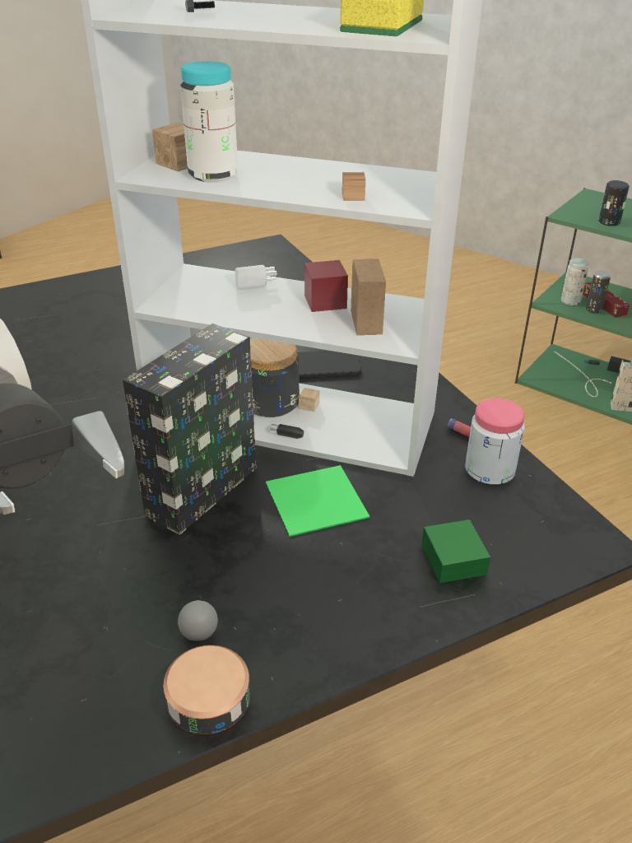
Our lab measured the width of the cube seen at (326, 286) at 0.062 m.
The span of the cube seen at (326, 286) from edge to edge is 0.062 m.
